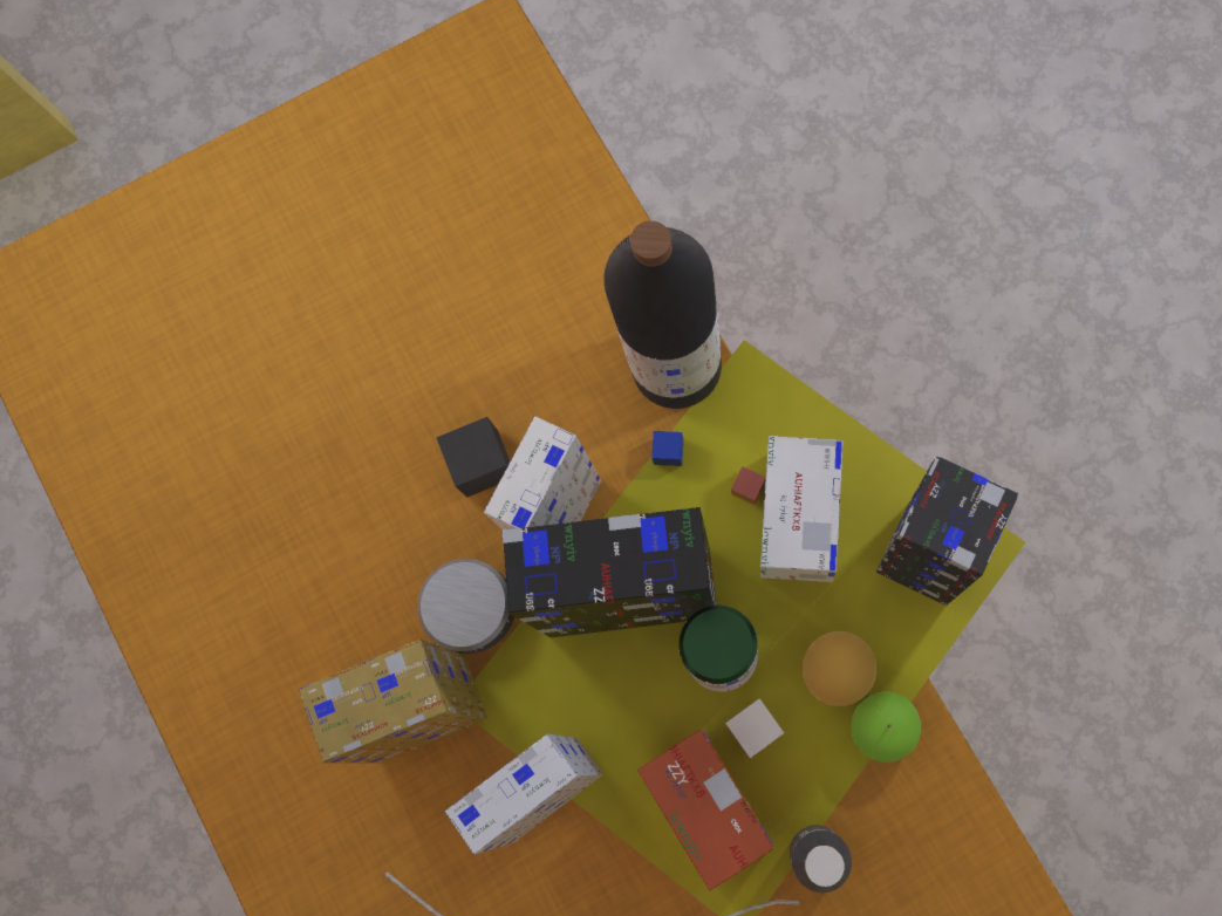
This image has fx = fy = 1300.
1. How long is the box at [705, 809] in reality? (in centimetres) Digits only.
11.6
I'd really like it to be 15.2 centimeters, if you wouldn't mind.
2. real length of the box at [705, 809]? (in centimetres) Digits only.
11.6
